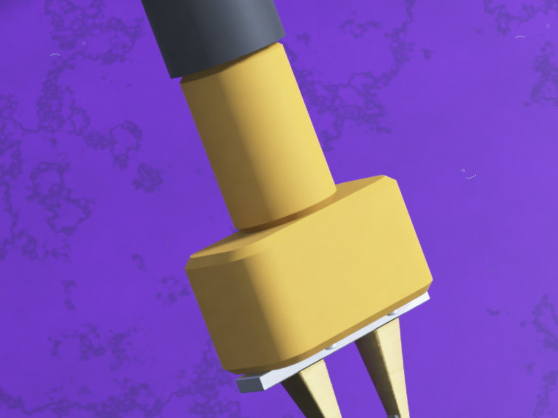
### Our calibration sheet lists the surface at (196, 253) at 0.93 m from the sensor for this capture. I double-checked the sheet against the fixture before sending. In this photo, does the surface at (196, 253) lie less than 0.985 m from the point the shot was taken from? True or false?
true

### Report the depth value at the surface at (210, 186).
1.157 m

